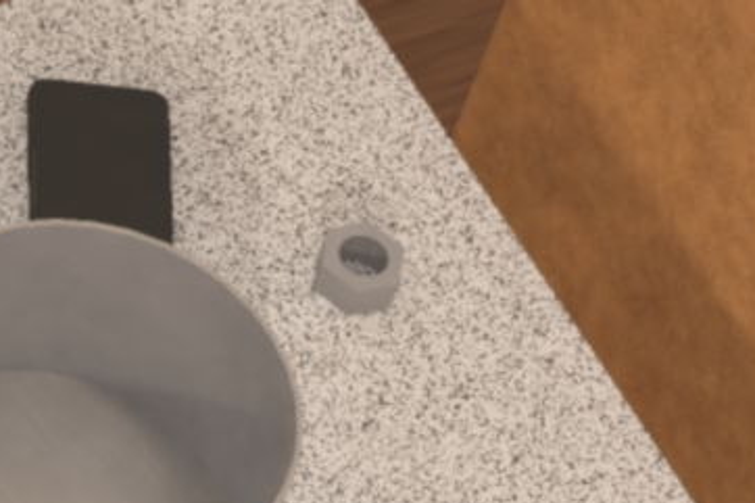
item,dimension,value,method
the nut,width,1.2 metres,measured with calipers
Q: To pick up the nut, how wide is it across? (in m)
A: Roughly 0.04 metres. The 1.2 metres figure must have the wrong number or unit.
